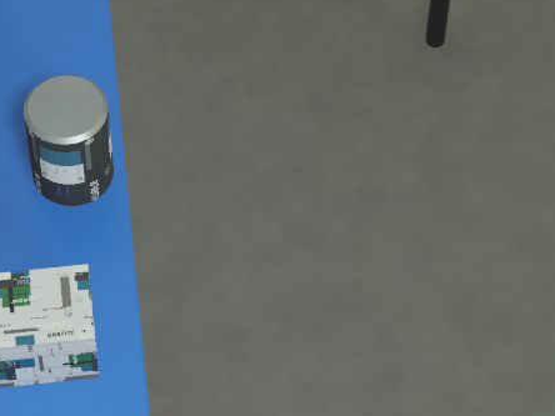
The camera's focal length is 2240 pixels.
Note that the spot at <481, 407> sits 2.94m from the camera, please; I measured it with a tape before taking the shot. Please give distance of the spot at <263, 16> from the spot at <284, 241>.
About 0.38m.

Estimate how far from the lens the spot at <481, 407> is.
2.94m.

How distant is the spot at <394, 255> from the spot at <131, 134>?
About 0.41m.

